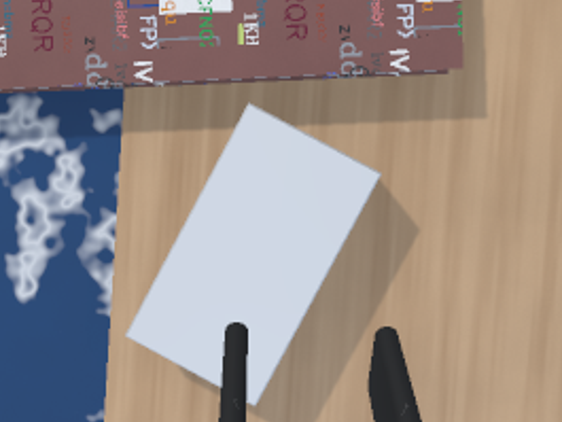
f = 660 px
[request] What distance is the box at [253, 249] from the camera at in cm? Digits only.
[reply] 25
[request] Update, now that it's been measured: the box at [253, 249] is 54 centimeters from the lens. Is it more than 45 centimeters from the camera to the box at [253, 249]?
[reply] Yes
